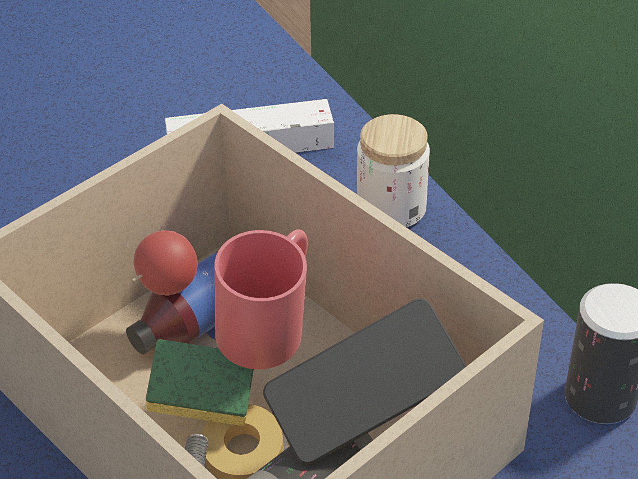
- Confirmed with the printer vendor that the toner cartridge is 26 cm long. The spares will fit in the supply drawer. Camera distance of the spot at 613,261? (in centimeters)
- About 176.1 cm.
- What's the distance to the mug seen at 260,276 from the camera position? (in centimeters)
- About 114.3 cm.
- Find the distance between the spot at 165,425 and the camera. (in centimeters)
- About 117.4 cm.
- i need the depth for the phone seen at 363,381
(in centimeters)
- About 105.8 cm.
